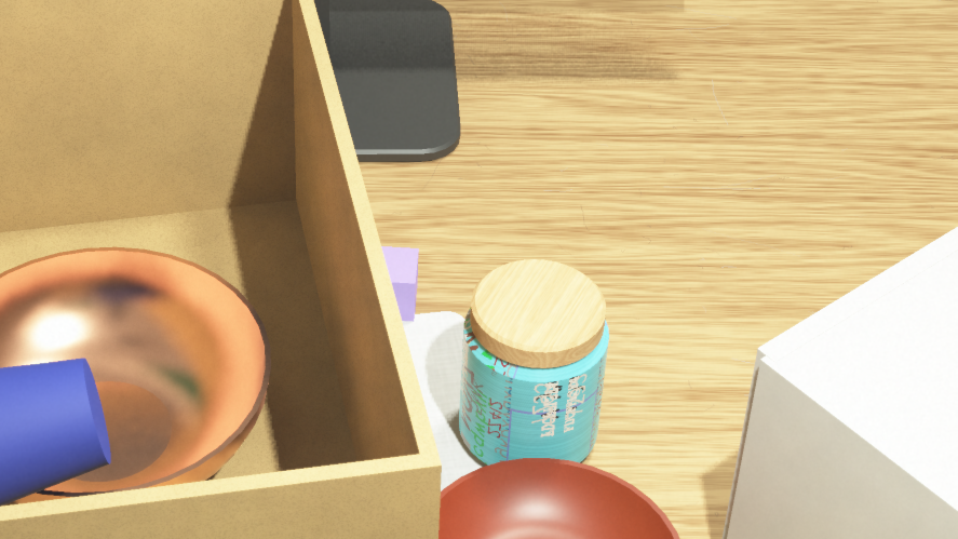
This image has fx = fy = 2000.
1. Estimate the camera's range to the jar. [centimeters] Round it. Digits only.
99
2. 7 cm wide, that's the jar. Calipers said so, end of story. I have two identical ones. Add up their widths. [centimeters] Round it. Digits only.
14
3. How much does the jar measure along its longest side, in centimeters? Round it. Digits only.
10
